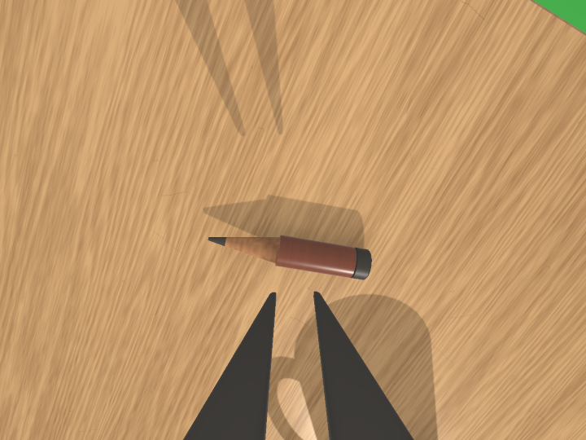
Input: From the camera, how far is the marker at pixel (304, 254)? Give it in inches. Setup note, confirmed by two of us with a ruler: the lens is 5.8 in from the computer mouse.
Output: Approximately 6.7 in
